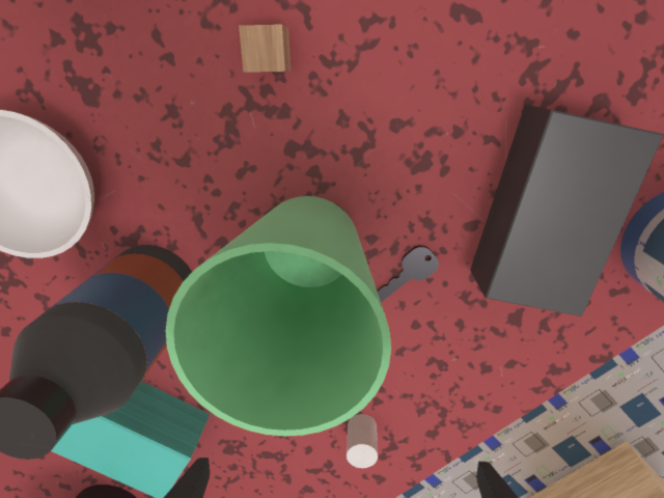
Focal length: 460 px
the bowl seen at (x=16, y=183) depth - 0.267 m
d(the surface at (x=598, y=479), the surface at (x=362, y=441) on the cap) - 1.352 m
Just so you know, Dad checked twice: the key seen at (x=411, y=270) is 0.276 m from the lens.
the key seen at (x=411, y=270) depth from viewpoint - 0.276 m
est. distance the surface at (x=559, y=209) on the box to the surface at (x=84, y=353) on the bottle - 0.228 m
